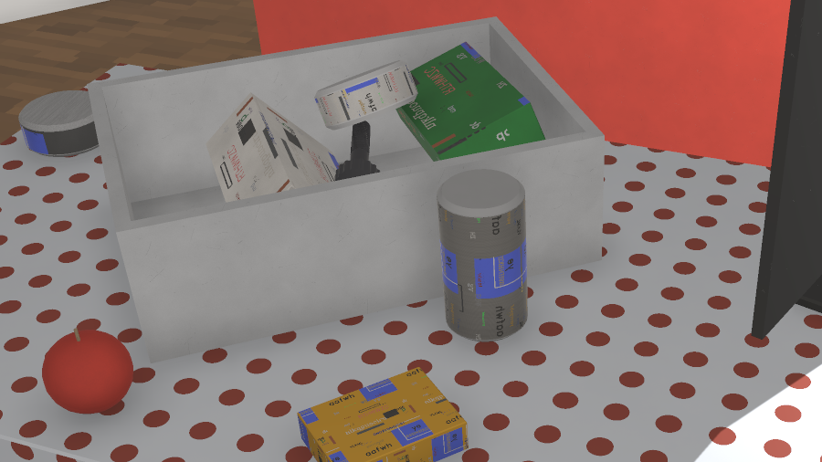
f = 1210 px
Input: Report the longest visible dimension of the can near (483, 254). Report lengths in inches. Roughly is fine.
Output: 5 inches.
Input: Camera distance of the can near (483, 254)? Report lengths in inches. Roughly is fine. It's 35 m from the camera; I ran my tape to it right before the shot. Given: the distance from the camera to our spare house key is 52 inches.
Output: It looks closer to 35 inches, so I'd double-check that 35 m.
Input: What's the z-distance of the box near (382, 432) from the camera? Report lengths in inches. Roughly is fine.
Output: 33 inches.
